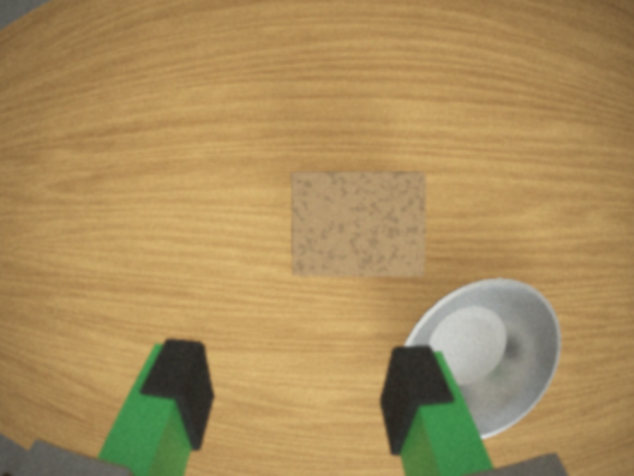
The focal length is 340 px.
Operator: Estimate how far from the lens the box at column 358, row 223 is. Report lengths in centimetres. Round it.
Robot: Around 17cm.
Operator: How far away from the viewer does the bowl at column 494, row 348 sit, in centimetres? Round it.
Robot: It's roughly 23cm from the lens.
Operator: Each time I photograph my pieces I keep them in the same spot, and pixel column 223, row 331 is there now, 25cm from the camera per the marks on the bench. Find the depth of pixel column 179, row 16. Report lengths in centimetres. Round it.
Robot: Depth: 23cm.
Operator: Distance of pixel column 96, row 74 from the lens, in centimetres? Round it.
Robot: The depth is 24cm.
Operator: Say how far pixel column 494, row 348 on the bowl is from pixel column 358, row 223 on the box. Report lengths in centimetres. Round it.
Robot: 16cm
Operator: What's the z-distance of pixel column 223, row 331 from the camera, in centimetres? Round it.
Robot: 25cm, as you mentioned.
